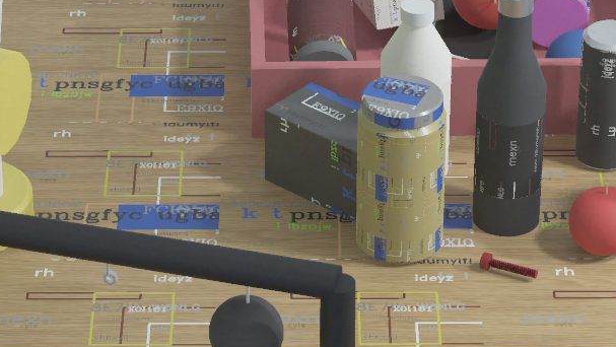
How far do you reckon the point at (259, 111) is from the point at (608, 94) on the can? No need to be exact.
0.3 m
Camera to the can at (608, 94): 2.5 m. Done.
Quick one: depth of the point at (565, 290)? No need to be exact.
2.4 m
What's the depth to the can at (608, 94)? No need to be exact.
2.5 m
